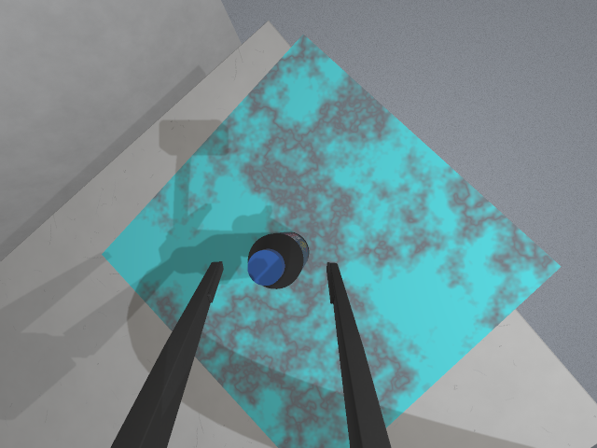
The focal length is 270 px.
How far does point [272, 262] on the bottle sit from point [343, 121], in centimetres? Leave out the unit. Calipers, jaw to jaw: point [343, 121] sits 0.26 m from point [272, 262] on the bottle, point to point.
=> 26
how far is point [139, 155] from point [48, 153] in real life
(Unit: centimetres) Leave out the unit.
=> 43.4
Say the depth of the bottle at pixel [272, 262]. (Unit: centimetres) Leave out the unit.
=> 25
